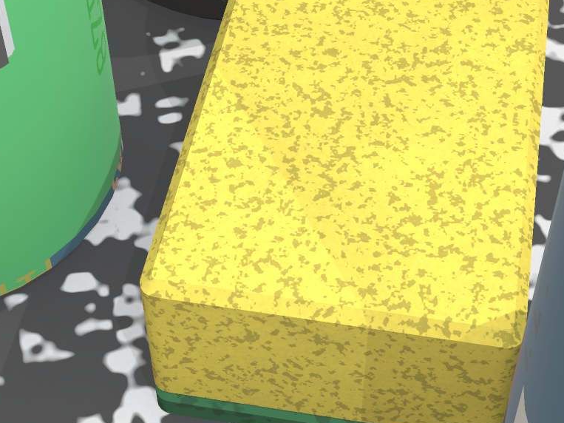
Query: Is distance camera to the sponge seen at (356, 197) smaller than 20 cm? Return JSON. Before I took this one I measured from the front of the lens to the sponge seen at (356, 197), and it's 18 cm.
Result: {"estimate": true}
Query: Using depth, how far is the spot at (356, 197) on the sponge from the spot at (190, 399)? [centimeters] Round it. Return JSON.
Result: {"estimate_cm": 4}
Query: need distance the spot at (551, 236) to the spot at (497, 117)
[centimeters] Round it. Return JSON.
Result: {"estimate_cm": 7}
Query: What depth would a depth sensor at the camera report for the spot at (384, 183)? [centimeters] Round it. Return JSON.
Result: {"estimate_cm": 18}
